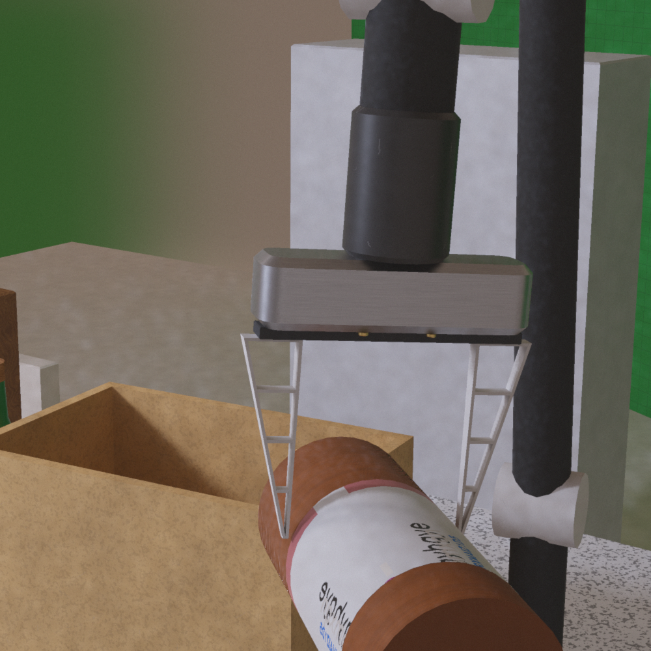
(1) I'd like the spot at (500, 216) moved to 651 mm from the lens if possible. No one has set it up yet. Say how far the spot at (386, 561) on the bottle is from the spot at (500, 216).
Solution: 2087 mm
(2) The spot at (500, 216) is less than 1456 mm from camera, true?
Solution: no
